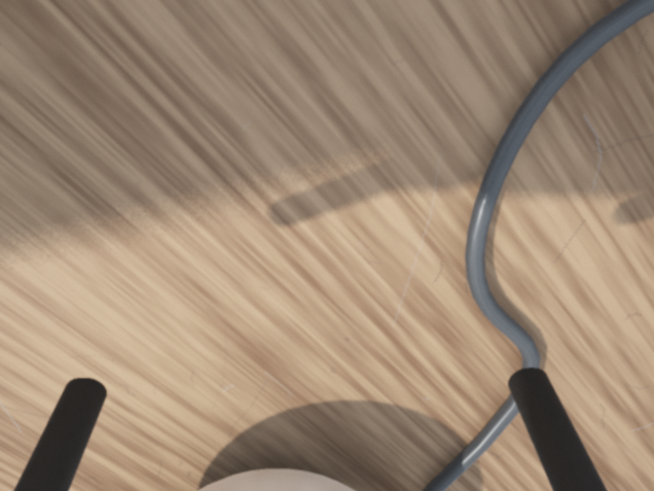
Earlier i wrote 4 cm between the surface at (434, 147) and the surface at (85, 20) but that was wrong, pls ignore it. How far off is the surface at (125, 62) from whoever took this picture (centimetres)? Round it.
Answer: 17
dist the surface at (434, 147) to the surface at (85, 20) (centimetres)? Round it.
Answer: 11
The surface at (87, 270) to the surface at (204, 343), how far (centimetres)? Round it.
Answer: 5
